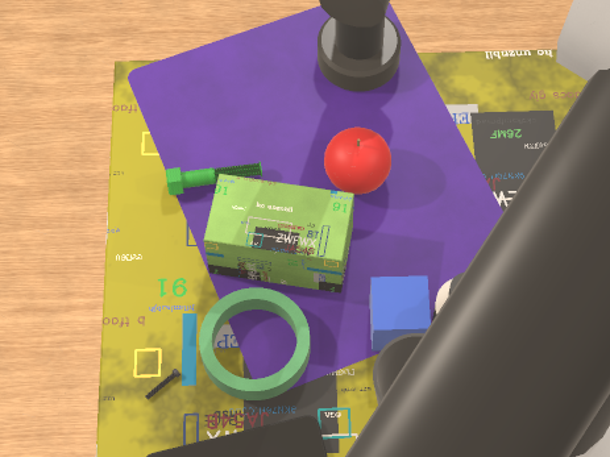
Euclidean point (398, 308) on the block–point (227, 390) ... 16.8 centimeters
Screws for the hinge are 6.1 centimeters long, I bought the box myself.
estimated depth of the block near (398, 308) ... 120.2 centimeters
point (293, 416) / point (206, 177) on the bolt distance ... 24.6 centimeters
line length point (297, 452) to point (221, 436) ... 6.7 centimeters
